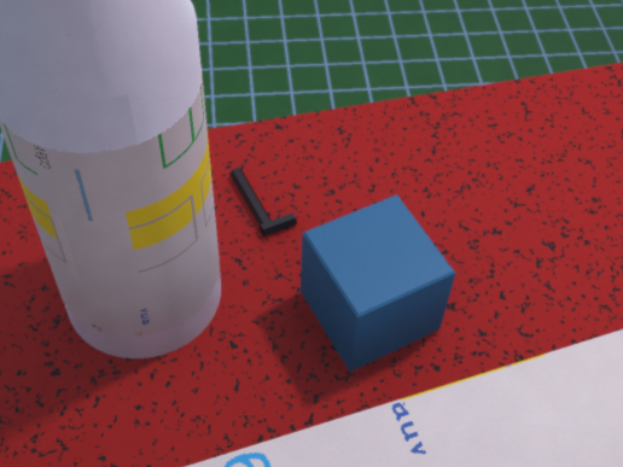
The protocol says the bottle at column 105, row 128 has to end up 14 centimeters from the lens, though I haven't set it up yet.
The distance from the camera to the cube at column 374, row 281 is 27.7 centimeters.
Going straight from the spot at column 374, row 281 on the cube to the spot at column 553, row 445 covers 7.3 centimeters.
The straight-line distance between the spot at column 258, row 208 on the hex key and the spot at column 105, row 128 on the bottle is 12.8 centimeters.
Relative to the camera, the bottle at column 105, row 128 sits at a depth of 21.1 centimeters.
